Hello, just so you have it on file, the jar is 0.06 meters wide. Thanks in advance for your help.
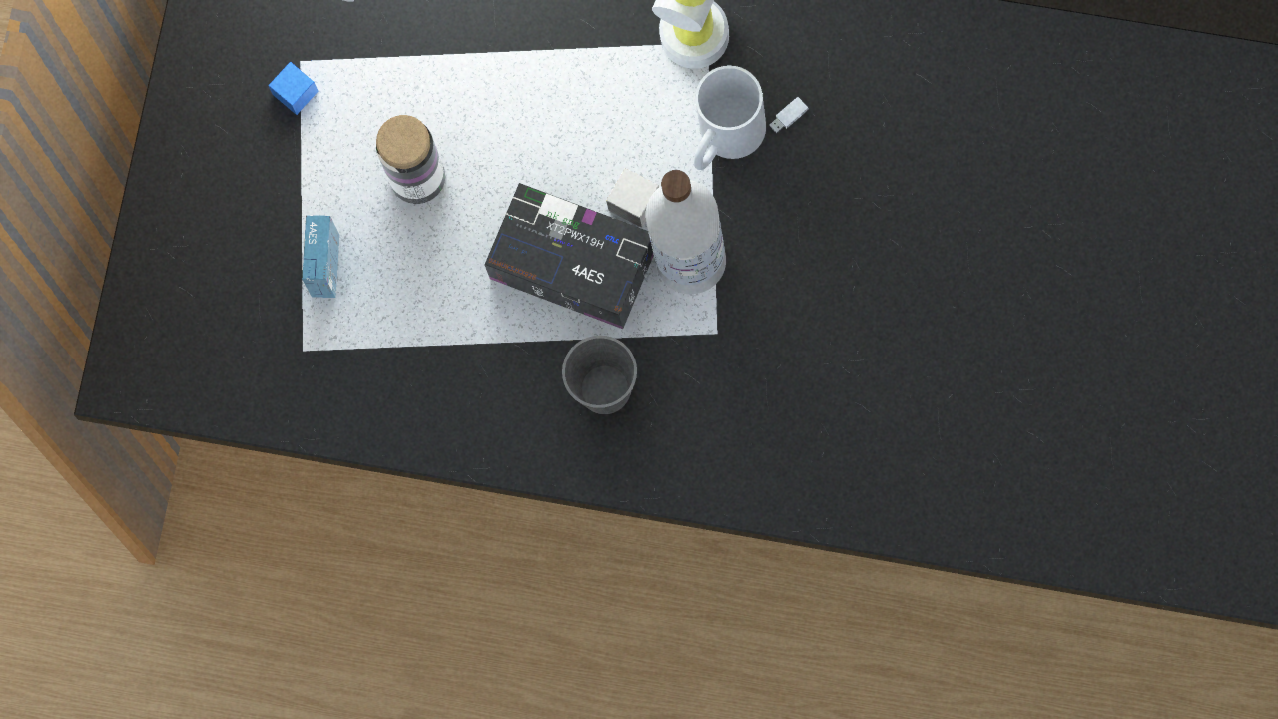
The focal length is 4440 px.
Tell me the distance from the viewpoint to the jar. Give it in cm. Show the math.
Actual size = 6.0 cm (from the question)
Opposite edges: (384, 170), (436, 148)
Apparent size = sqrt((436 - 384)**2 + (170 - 148)**2) = 56 px
Distance from the camera = focal length * actual size / apparent size = 4440 * 6.0 / 56 = 475.7 cm
